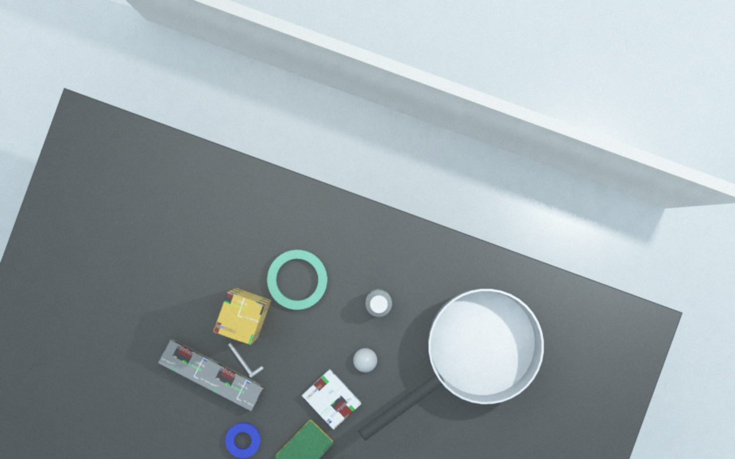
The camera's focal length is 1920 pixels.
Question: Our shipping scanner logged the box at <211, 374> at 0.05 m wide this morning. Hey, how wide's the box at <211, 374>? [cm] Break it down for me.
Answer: True span = 5.0 cm, as given
There's nothing to calculate: the width is 5.0 cm.
